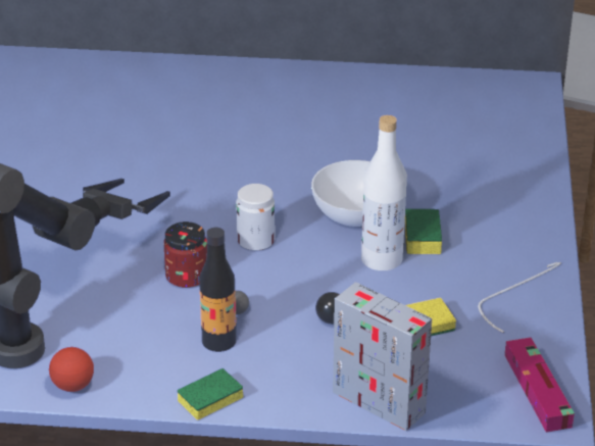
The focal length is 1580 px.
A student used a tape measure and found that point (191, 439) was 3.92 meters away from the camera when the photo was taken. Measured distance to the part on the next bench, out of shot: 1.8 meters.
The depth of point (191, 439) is 3.92 meters.
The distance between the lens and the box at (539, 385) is 2.98 meters.
